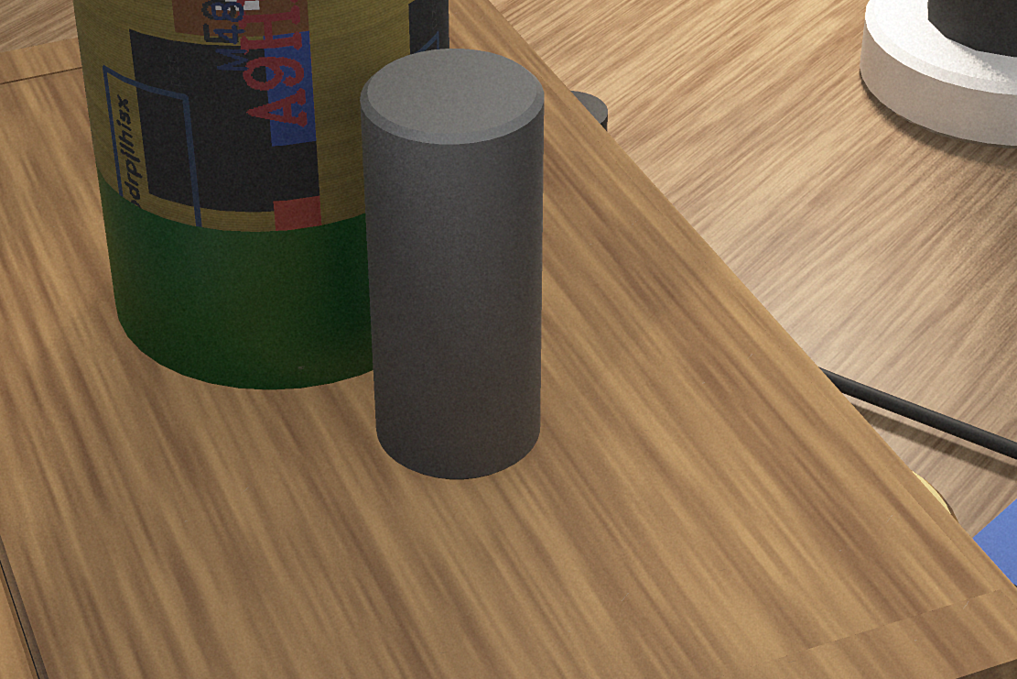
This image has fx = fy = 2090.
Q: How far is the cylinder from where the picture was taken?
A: 38.2 cm
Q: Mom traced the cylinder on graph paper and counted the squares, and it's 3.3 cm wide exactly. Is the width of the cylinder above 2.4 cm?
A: Yes
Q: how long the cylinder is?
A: 8.6 cm
